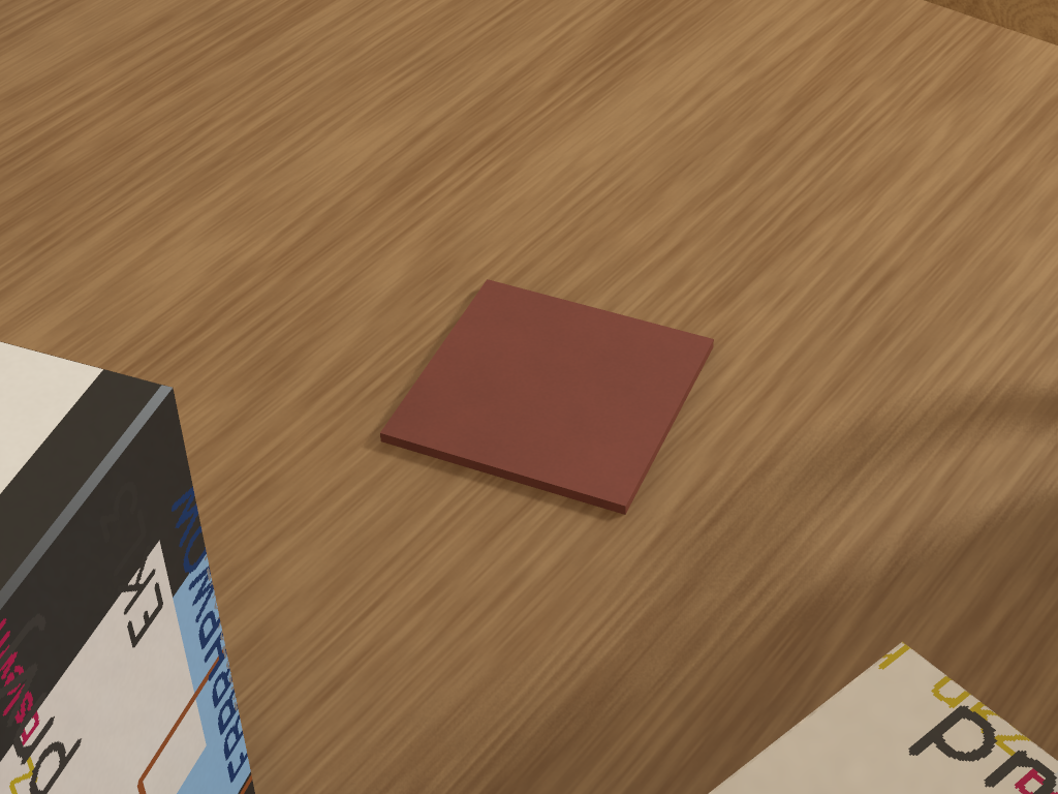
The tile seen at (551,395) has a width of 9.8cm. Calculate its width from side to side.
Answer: That's given as 9.8cm.
